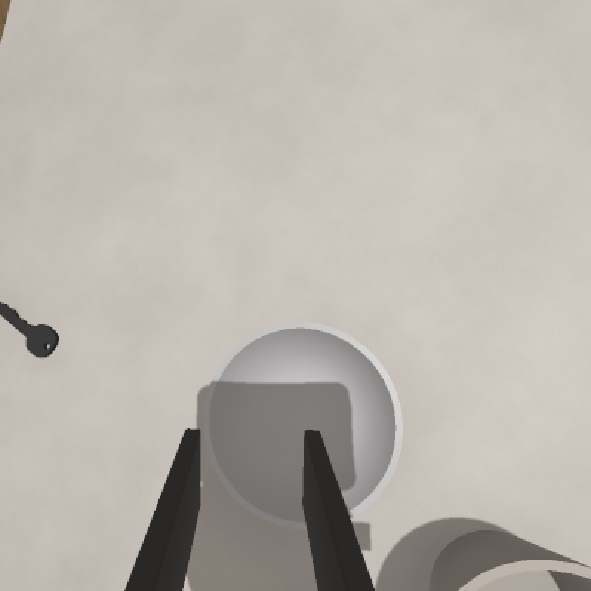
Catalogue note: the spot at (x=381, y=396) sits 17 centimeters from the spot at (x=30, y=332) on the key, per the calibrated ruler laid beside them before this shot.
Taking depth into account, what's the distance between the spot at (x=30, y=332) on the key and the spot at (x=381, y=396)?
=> 17 centimeters.
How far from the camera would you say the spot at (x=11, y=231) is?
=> 24 centimeters.
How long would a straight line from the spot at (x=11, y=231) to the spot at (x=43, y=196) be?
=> 2.6 centimeters.
